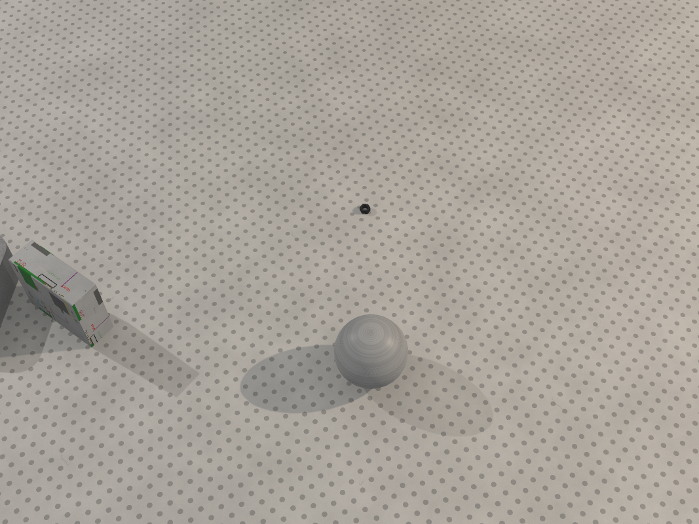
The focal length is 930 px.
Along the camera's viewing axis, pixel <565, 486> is 777 mm out.
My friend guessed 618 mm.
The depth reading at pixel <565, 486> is 777 mm.
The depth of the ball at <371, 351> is 786 mm.
